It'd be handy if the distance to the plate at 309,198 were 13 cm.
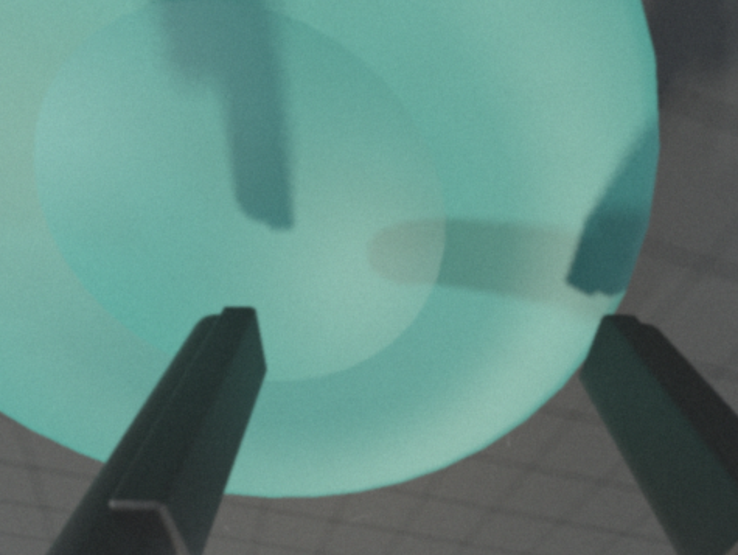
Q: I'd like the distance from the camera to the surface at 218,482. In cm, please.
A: 7 cm
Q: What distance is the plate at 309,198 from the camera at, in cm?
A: 11 cm
